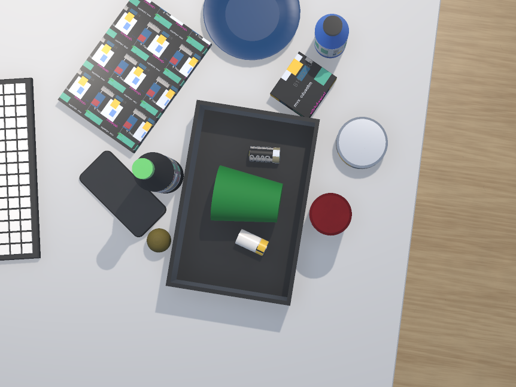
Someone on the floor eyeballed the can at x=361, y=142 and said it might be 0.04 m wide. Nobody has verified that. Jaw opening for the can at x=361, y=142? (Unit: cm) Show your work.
Distance ≈ 156.0 cm
Edges: (336, 142), (387, 142)
Span in pixels = 387 - 336 = 51 px
Focal length ≈ 950 px
True span = distance * span in pixels / focal length = 156.0 * 51 / 950 = 8.4 cm
